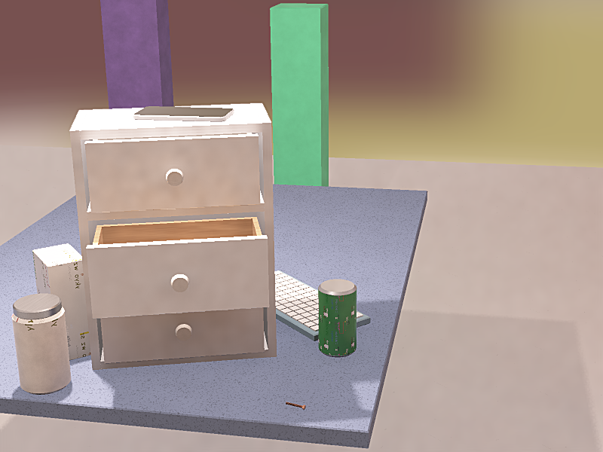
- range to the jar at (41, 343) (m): 1.4
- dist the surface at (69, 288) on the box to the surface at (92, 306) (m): 0.2
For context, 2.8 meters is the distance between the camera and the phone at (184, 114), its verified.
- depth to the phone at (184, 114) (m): 2.8
